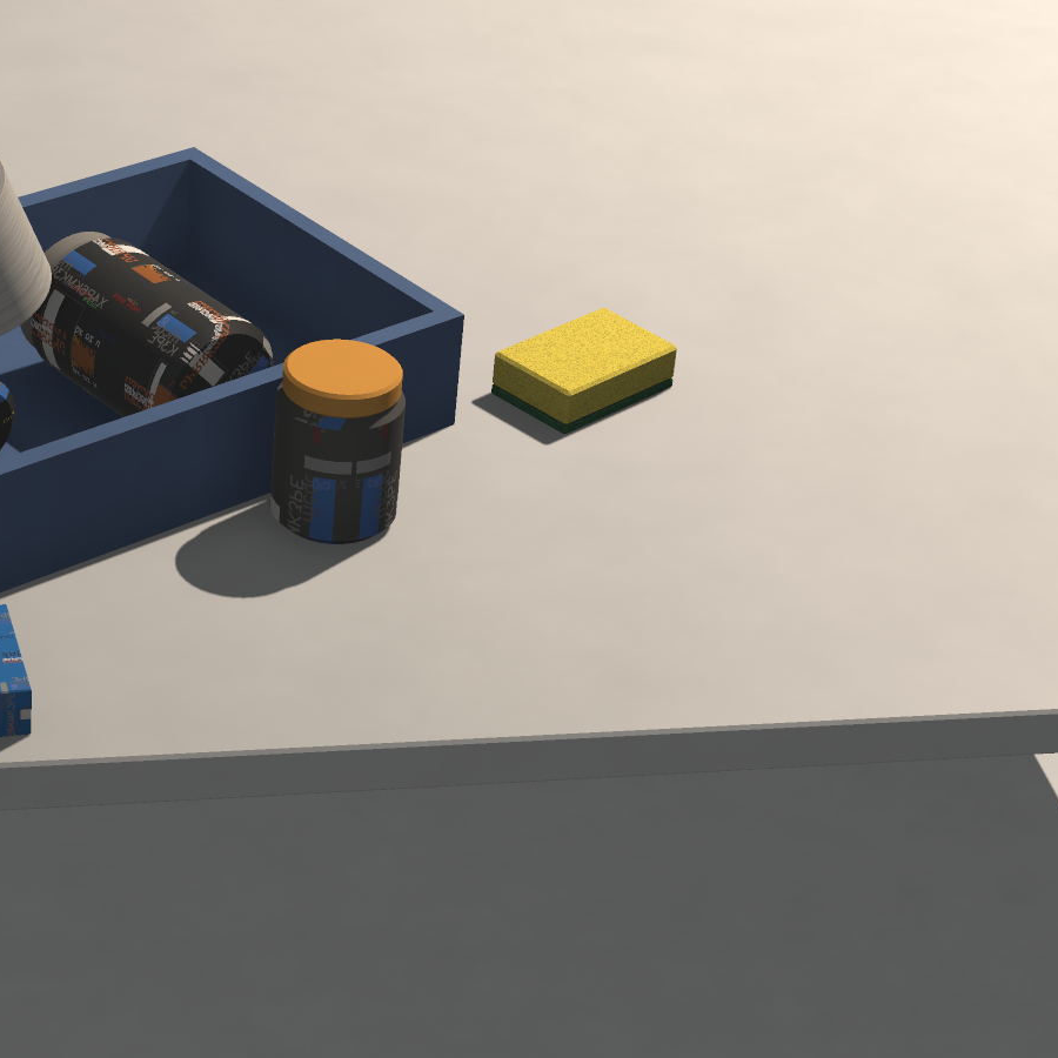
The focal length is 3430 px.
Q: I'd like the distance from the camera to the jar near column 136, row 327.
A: 1.96 metres
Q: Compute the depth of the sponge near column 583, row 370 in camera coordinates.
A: 2.07 metres
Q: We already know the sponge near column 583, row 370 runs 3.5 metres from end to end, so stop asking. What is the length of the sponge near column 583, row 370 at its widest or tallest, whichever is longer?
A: It looks closer to 0.11 metres, so I'd double-check that 3.5 metres.
